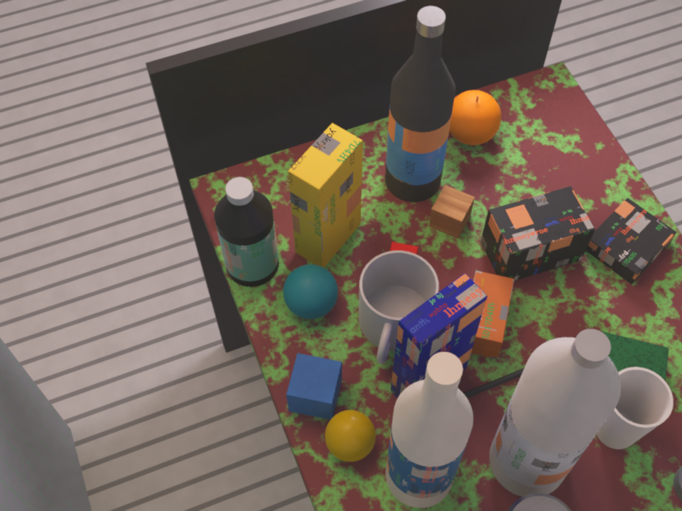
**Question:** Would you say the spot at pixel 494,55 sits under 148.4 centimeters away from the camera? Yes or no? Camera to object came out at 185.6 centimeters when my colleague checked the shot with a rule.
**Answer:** No.

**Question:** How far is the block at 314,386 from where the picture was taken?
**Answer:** 140.4 centimeters.

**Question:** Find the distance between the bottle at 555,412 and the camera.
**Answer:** 110.8 centimeters.

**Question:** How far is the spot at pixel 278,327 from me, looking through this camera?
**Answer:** 153.5 centimeters.

